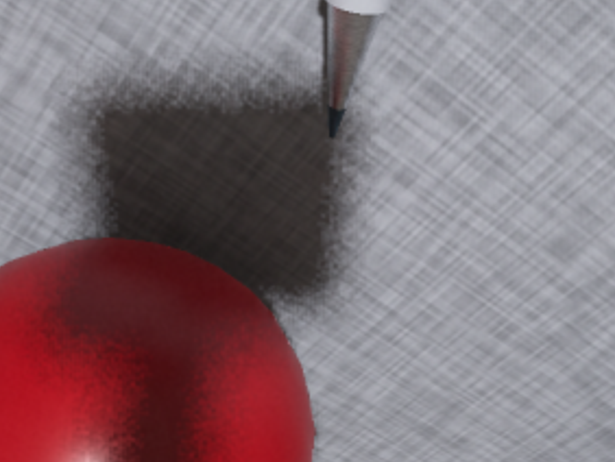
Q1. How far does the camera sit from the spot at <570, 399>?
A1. approx. 18.1 cm

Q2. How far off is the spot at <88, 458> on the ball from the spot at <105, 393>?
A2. approx. 0.9 cm

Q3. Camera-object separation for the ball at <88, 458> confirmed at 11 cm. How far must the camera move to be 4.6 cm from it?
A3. 6.4 cm

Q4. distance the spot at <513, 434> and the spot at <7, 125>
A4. approx. 13.1 cm

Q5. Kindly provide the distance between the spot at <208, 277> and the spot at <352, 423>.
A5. approx. 7.3 cm

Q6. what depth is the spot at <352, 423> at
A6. approx. 19.2 cm

